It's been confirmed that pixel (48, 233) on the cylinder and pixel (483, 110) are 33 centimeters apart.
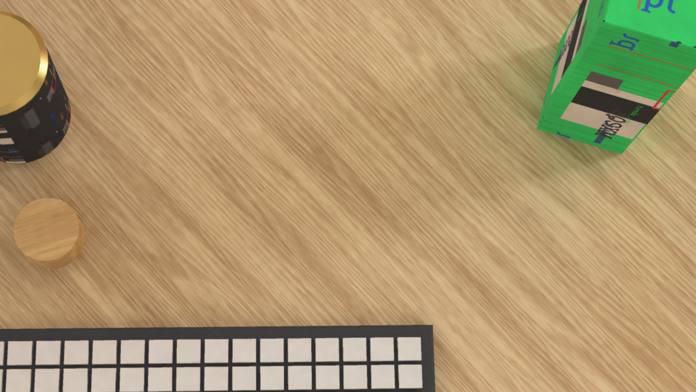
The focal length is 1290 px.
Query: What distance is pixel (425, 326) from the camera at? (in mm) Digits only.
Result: 905
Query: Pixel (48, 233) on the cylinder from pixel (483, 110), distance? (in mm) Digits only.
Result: 330
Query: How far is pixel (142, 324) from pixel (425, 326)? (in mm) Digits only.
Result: 199
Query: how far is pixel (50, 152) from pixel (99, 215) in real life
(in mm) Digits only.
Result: 59
